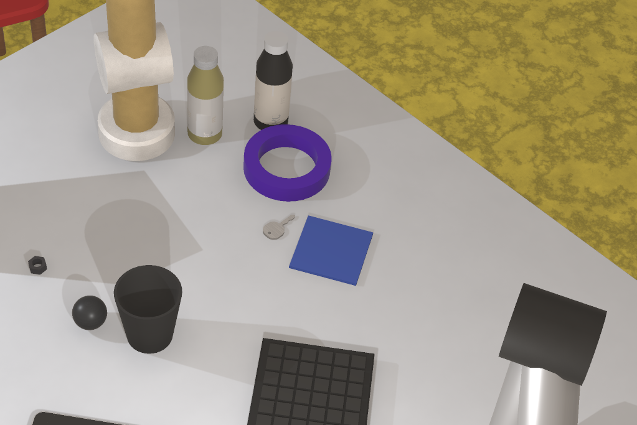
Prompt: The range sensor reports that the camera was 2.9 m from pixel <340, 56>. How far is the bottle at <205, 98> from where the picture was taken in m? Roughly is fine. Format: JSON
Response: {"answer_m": 1.5}

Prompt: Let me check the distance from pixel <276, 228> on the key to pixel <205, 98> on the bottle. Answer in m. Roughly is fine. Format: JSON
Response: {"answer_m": 0.2}

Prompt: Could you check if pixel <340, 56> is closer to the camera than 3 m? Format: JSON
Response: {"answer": true}

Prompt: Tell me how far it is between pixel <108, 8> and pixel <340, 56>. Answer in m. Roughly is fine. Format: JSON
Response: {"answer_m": 1.5}

